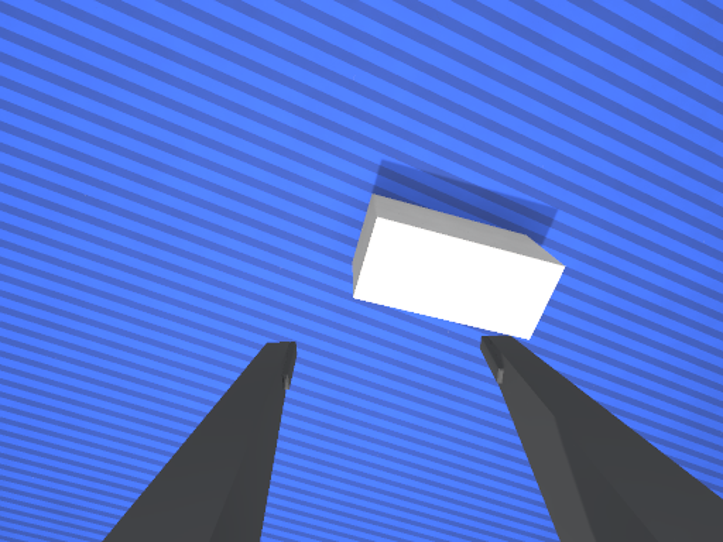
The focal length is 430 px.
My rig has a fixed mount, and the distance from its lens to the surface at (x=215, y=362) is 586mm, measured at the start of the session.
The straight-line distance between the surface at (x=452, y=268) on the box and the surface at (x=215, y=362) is 356mm.
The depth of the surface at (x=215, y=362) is 586mm.
